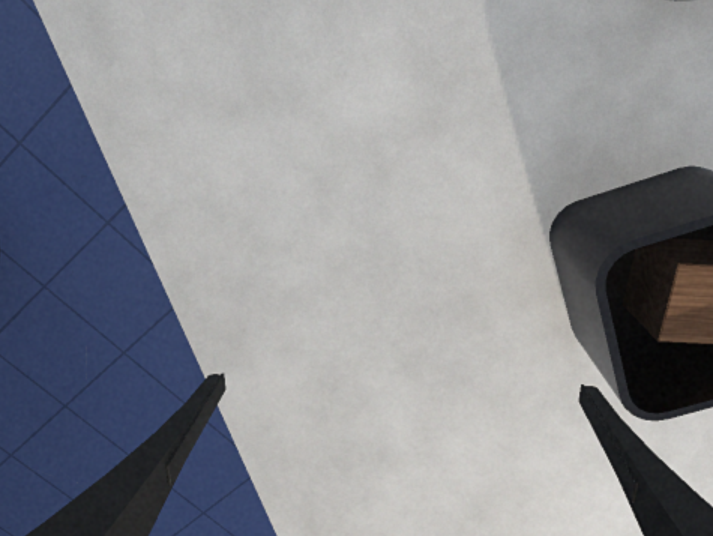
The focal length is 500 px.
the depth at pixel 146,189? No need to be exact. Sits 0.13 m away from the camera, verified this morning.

0.13 m

